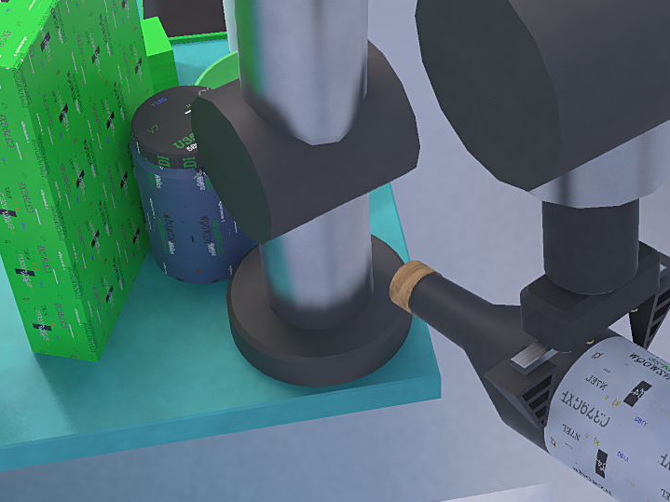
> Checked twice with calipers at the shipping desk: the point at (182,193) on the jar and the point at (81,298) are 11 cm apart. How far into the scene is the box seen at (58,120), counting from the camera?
The range from the camera to the box seen at (58,120) is 102.1 cm.
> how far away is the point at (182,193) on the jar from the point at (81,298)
The direct distance between the point at (182,193) on the jar and the point at (81,298) works out to 11 cm.
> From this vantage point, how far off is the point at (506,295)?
Measured from the camera, the point at (506,295) is 204.6 cm away.
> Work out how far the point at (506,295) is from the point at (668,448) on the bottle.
The Euclidean distance from the point at (668,448) on the bottle to the point at (506,295) measures 130.3 cm.
